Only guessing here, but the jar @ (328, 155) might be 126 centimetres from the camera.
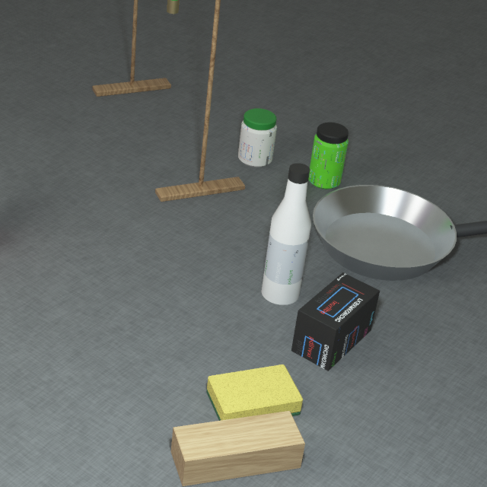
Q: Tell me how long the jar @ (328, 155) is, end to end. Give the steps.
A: Depth ~ 192.1 cm
Opposite edges: (322, 188), (334, 122)
Span in the image = sqrt((334 - 322)**2 + (188 - 122)**2) = 67 px
Focal length ~ 1070 px
Real span = depth * span in the image / focal length = 192.1 * 67 / 1070 = 12.0 cm
